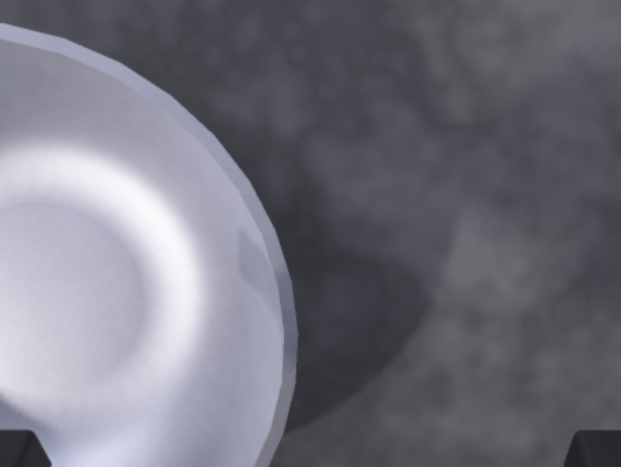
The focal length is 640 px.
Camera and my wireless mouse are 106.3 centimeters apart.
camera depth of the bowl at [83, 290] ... 17.1 centimeters.
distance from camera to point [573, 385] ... 18.4 centimeters.
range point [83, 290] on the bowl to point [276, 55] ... 7.9 centimeters.
